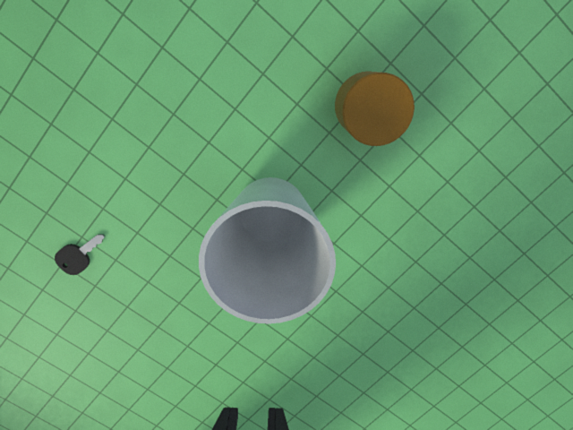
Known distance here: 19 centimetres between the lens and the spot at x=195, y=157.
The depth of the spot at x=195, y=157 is 19 centimetres.
